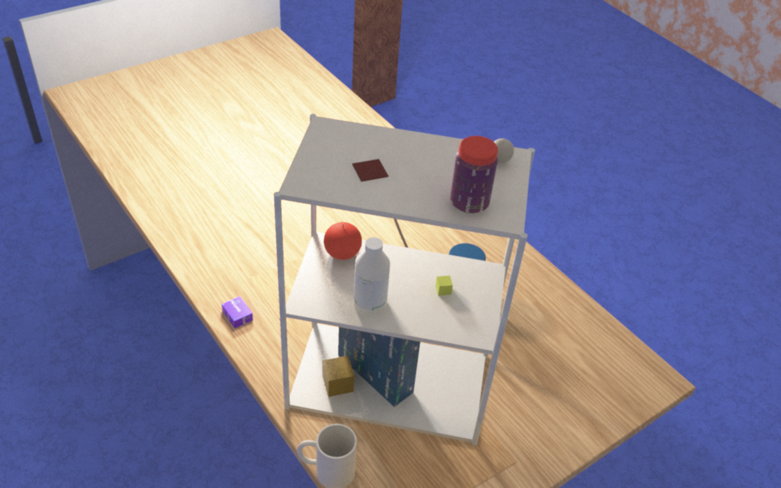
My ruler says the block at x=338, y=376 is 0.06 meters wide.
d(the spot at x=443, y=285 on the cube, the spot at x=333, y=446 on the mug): 0.37 meters
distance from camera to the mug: 1.5 meters
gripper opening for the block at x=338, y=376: 0.06 meters
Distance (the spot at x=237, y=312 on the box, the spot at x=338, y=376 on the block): 0.3 meters
